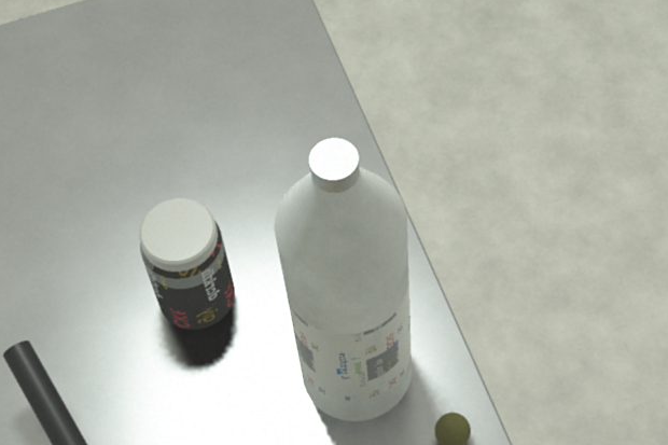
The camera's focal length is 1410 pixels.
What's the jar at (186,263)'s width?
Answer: Just about 59 mm.
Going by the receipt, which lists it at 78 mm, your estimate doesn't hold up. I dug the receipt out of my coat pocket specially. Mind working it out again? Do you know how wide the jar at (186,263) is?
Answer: It's 78 mm, as stated.
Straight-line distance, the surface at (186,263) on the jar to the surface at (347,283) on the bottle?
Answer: 256 mm
